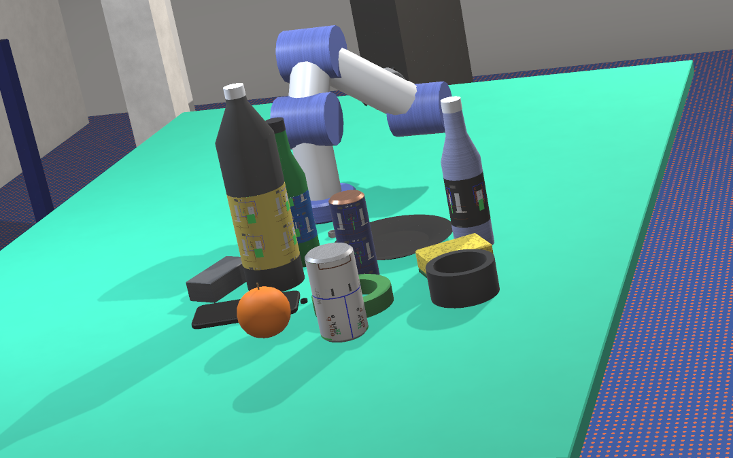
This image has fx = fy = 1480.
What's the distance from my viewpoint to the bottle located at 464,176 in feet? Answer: I'd say 7.1 ft.
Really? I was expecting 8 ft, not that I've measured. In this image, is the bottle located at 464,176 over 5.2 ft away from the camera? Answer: Yep
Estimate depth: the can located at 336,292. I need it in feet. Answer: About 6.4 ft.
